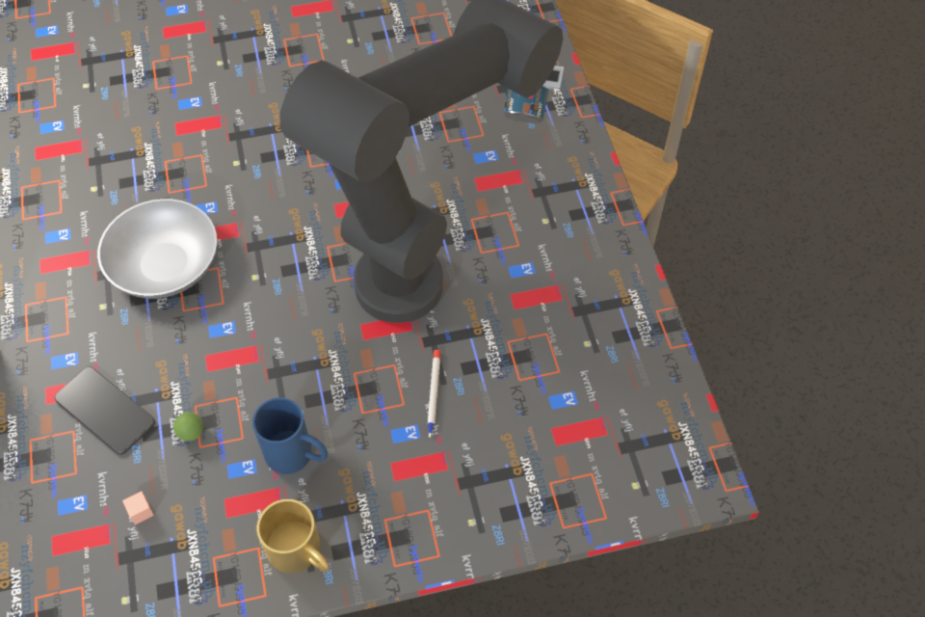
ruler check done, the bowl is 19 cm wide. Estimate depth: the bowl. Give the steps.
Real size ≈ 19.0 cm (your figure)
Opposite edges: (98, 248), (215, 248)
Apparent size = 215 - 98 = 117 px
Focal length ≈ 1120 px
Distance = focal length · real size / apparent size = 1120 · 19.0 / 117 = 181.9 cm
